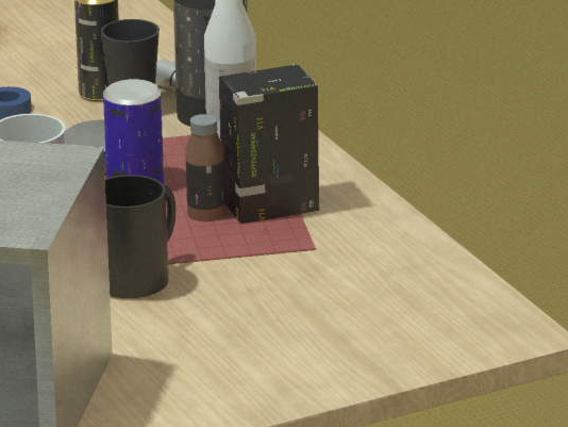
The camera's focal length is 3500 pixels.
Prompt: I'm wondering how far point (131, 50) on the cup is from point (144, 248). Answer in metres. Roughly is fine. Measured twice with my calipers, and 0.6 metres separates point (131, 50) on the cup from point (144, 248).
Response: 0.6

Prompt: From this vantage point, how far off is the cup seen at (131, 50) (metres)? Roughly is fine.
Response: 5.5

